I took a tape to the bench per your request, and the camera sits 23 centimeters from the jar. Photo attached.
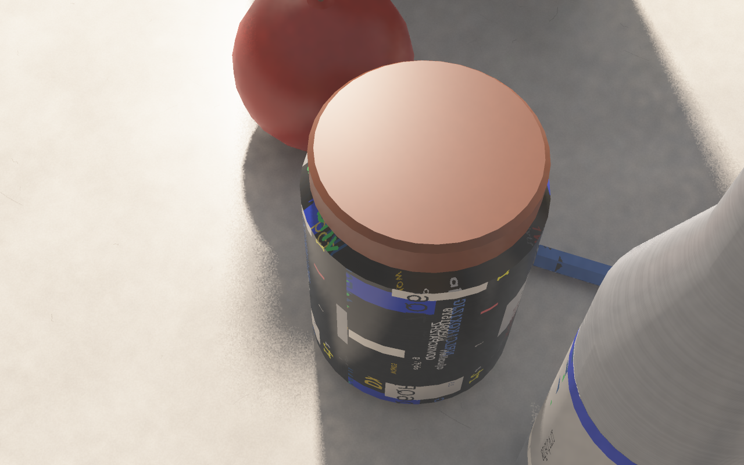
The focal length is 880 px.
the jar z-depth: 23 centimeters
